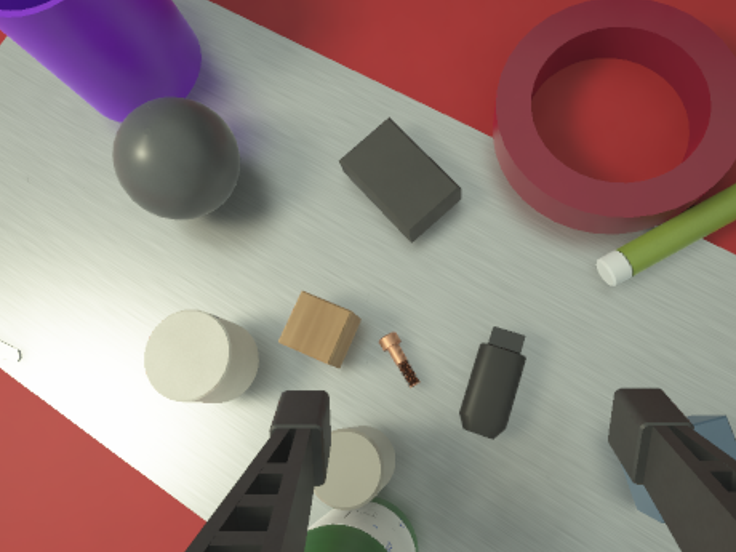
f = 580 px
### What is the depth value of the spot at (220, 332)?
about 9.6 in

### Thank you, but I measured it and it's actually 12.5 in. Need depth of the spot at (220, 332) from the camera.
12.5 in

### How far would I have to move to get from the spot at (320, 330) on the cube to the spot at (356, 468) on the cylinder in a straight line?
about 3.1 in

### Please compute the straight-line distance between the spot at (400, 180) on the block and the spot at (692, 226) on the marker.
about 6.6 in

